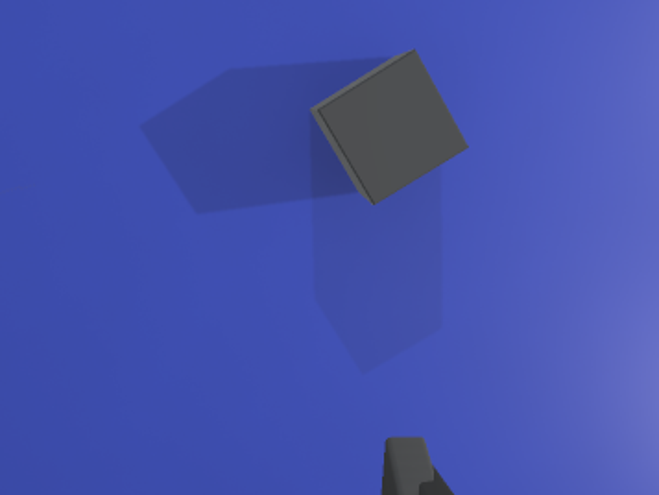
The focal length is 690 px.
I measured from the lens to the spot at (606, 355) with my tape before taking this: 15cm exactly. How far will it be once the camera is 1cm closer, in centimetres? That comes to 14cm.
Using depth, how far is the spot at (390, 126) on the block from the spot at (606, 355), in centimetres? I get 7.3cm.
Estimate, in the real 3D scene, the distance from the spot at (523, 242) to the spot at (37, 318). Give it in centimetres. Straight line: 9.9cm.
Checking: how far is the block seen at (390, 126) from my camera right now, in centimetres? 11.7cm from the camera.
